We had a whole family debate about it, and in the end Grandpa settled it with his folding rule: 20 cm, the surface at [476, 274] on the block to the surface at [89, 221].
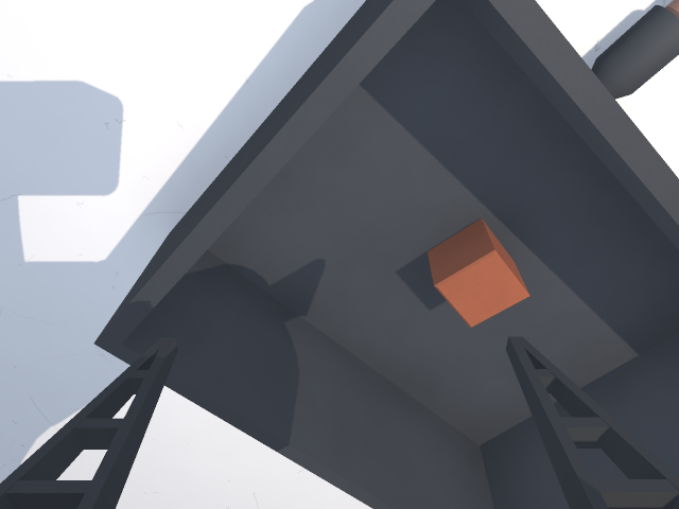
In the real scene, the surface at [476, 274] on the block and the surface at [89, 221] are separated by 20 cm, point to point.
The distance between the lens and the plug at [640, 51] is 19 cm.
